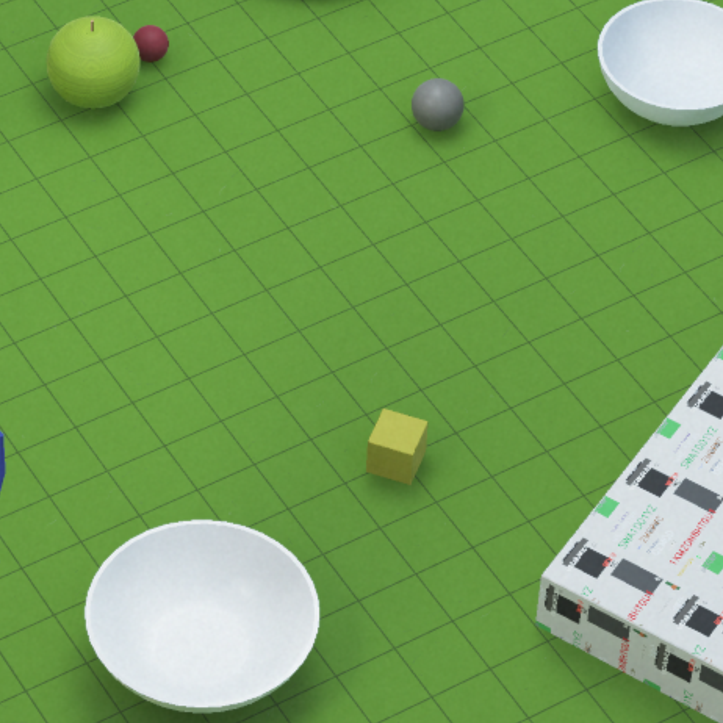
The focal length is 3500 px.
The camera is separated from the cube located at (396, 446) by 240 cm.
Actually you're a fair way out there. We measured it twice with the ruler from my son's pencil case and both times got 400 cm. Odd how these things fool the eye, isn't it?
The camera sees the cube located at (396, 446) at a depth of 400 cm.
